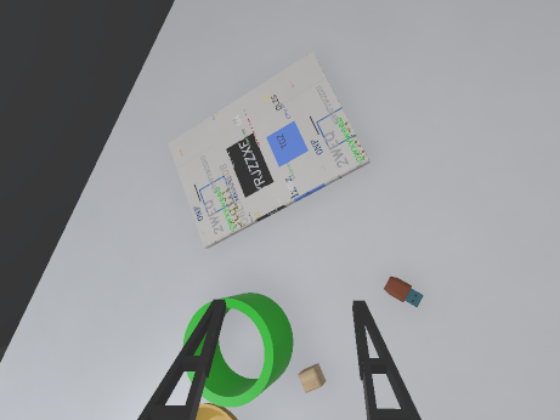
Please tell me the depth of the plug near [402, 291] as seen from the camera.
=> approx. 309 mm
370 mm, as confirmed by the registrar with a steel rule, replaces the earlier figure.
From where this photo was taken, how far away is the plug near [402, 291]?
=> 370 mm
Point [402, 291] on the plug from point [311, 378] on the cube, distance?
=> approx. 137 mm
